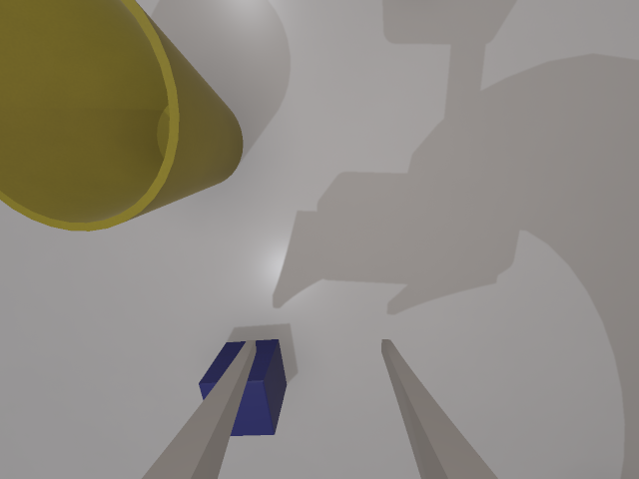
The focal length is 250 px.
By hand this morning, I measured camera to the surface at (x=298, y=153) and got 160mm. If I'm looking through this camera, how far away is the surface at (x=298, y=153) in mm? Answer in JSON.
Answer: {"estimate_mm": 160}
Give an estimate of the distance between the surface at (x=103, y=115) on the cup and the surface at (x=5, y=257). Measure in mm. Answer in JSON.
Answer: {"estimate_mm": 165}
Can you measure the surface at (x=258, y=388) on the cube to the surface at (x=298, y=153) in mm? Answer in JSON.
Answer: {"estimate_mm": 147}
